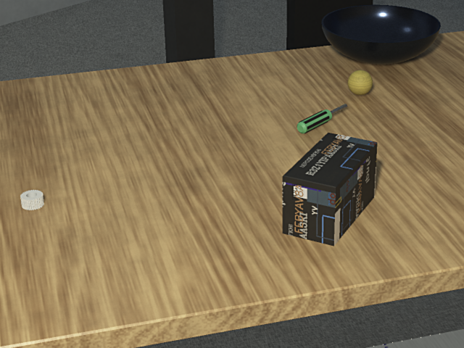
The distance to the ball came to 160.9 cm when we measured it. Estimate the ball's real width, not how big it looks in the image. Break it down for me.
Depth = 160.9 cm (given)
Opposite edges: (348, 82), (372, 82)
Size in pixels = 372 − 348 = 24 px
Focal length ≈ 980 px
Physical size = depth × size in pixels / focal length = 160.9 × 24 / 980 = 3.9 cm
